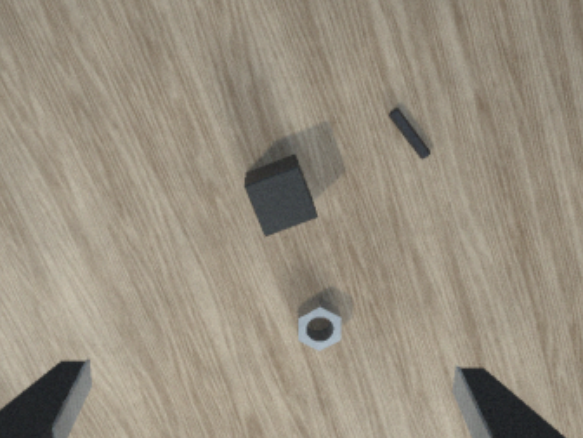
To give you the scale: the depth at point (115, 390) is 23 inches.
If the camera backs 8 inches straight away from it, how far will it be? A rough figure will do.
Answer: 31 inches
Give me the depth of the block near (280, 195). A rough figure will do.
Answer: 19 inches
